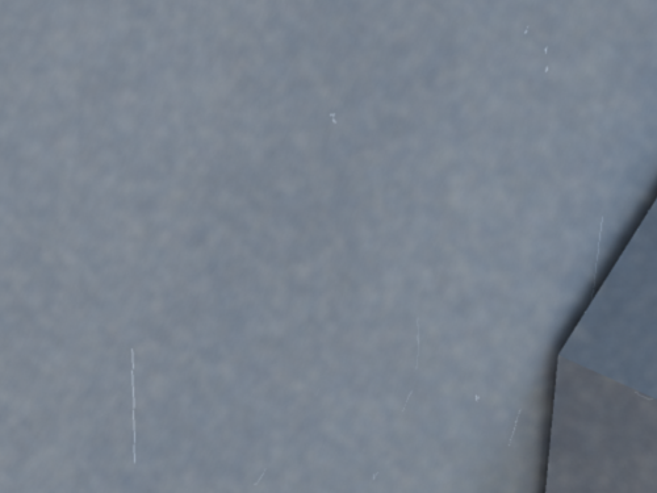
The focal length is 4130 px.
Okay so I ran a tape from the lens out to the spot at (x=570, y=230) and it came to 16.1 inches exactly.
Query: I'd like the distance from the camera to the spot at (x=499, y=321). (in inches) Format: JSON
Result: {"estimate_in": 15.7}
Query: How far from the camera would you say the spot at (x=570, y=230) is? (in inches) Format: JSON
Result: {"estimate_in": 16.1}
